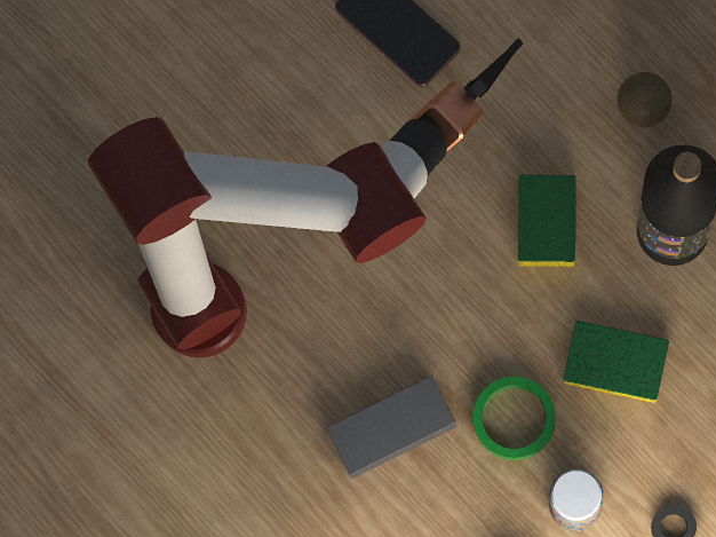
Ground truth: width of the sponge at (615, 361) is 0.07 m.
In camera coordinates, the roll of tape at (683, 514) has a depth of 2.6 m.
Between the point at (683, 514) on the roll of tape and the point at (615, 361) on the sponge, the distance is 0.18 m.
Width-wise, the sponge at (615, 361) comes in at 0.07 m.
